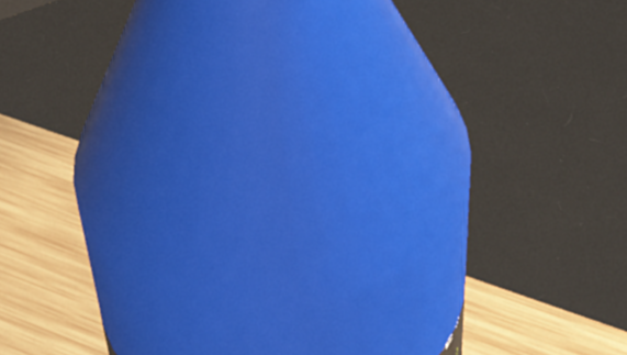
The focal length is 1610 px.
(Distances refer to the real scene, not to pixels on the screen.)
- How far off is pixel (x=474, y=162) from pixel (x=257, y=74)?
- 141.8 cm.
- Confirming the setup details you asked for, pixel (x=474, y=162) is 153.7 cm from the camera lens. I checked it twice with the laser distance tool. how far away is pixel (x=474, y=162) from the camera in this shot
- 153.7 cm.
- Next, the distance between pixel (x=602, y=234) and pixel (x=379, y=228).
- 123.6 cm.
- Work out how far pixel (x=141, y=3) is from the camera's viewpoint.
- 25.4 cm.
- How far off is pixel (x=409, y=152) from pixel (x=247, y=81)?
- 3.2 cm.
